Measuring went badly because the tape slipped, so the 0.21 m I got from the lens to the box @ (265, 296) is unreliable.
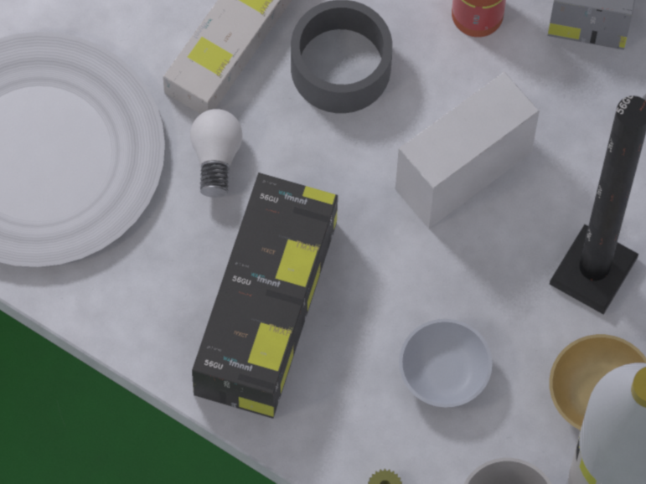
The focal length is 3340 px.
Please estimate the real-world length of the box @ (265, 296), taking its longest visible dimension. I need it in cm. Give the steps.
Depth ≈ 291.9 cm
Endpoints: (228, 405), (300, 184)
Apparent size = √((300 − 228)² + (405 − 184)²) = 232 px
Actual size = depth × apparent size / focal length = 291.9 × 232 / 3340 = 20.3 cm
